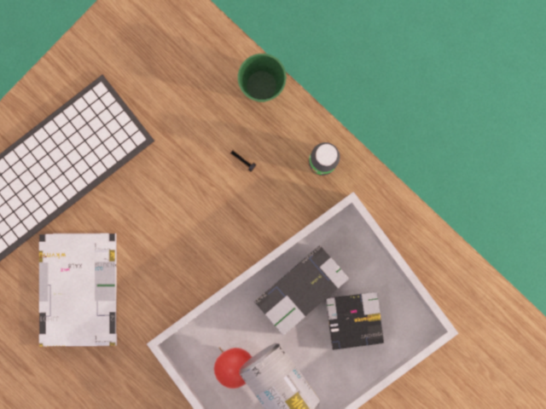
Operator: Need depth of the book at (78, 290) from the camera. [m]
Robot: 2.35m
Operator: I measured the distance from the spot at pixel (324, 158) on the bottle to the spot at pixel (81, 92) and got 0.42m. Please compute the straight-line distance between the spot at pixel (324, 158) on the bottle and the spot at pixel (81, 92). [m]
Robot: 0.42m
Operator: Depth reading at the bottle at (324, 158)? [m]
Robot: 2.38m
